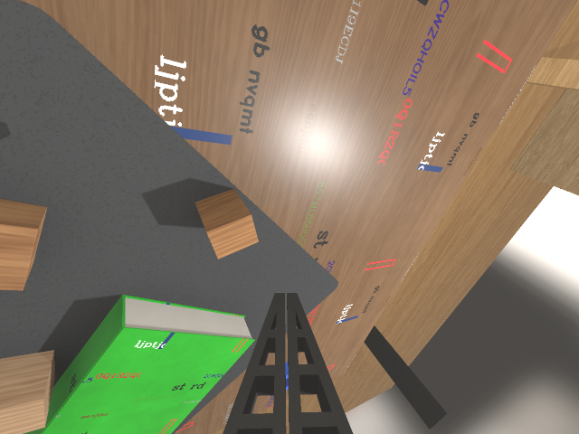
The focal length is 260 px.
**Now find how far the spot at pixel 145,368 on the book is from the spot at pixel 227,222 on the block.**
Around 16.1 centimeters, point to point.

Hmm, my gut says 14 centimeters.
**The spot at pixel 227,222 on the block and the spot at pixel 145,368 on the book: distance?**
About 16.1 centimeters apart.

